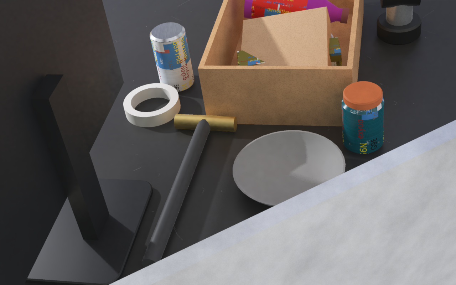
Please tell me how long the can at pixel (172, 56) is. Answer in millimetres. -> About 134 millimetres.
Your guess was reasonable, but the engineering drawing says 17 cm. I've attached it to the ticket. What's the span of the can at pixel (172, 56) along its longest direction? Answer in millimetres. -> 170 millimetres.
